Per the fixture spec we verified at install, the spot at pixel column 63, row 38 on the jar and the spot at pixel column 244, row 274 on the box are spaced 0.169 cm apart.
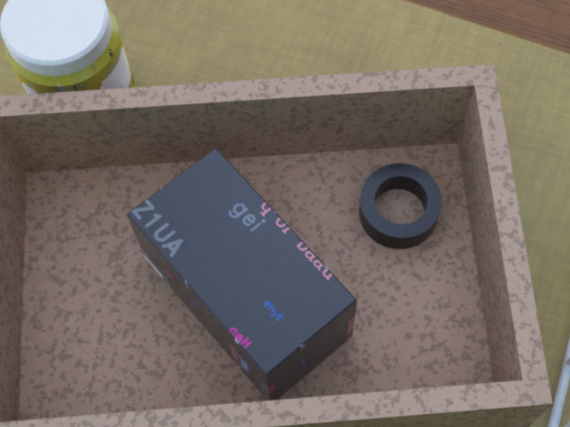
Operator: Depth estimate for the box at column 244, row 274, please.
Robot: Roughly 0.53 m from the viewpoint.
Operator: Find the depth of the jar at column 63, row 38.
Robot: It's about 0.564 m away.
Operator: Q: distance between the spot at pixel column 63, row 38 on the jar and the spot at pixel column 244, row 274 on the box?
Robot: I think there's been a mix-up: it looks like 0.169 m, not 0.169 cm.
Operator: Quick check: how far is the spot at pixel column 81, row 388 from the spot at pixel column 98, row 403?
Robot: ~0.014 m
